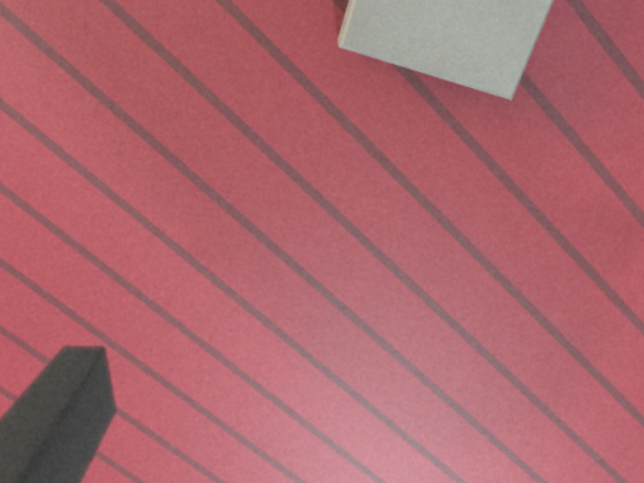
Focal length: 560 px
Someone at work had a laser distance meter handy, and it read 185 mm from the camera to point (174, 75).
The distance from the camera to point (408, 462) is 254 mm.
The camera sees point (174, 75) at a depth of 185 mm.
